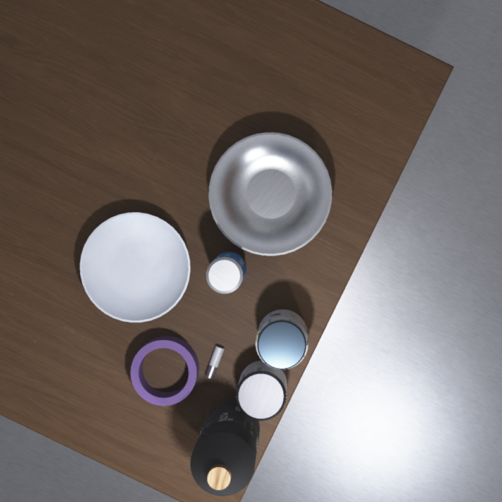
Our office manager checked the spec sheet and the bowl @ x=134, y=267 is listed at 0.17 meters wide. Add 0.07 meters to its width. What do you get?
0.24 meters.
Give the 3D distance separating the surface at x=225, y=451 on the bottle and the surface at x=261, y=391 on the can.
0.17 meters.
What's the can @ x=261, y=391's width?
0.07 meters.
